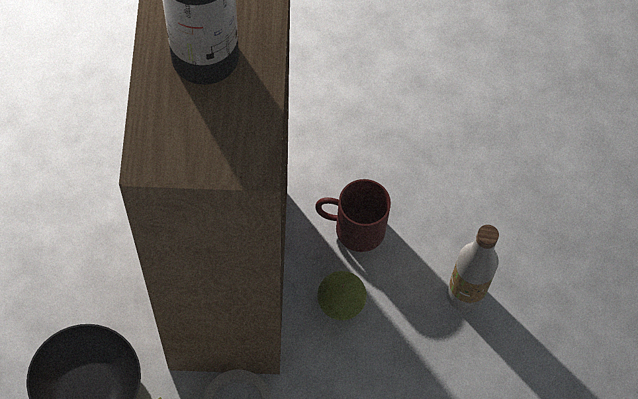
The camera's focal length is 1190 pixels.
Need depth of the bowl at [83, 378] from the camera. 5.9 ft
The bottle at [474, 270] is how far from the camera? 5.8 ft
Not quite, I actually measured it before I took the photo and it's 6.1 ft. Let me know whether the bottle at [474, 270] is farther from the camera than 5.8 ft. yes
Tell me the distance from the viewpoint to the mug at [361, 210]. 6.8 ft
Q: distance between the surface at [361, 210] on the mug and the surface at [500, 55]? 1.4 ft
